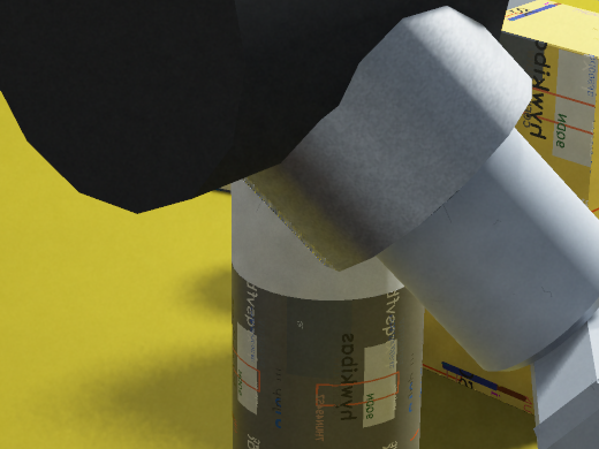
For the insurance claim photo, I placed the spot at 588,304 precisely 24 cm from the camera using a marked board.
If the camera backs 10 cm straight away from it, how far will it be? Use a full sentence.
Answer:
It works out to 34 cm.
